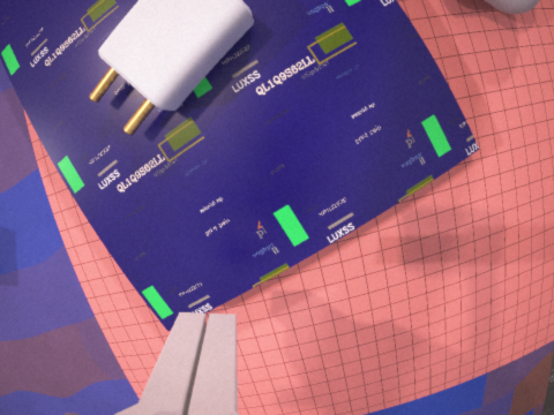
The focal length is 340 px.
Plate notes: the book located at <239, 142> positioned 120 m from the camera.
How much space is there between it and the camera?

About 120 mm, going by the photo. Is 120 m a typo?

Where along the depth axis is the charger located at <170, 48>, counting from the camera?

94 mm

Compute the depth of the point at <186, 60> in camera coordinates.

96 mm

